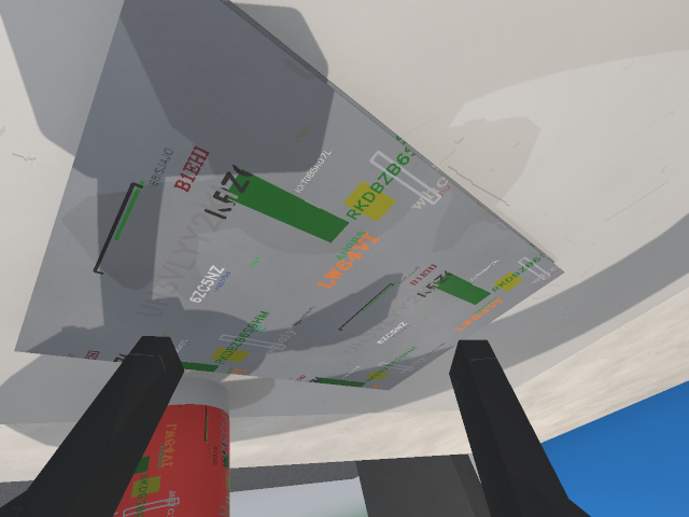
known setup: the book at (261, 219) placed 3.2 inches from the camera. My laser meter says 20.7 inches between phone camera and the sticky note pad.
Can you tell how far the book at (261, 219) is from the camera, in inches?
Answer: 3.2 inches.
